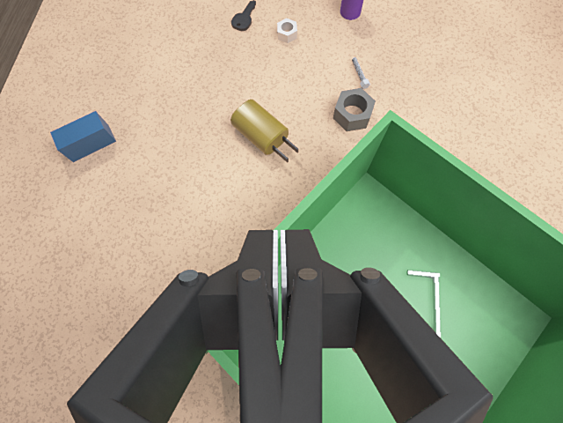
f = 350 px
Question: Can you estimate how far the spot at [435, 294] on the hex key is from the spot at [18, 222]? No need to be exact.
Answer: 14 inches

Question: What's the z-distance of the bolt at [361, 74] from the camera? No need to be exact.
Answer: 13 inches

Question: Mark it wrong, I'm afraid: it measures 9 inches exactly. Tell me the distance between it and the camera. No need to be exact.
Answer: 9 inches

